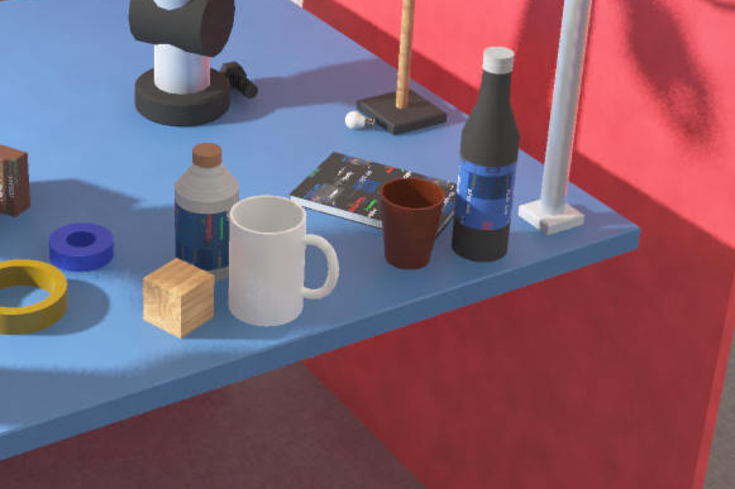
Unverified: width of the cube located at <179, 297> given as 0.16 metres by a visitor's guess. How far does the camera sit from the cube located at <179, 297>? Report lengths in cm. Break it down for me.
Actual span ≈ 6.8 cm
Opposite edges: (143, 298), (213, 298)
Span in the image = 213 − 143 = 70 px
Focal length ≈ 1480 px
Depth = focal length × actual span ÷ span in the image = 1480 × 6.8 ÷ 70 = 143.8 cm
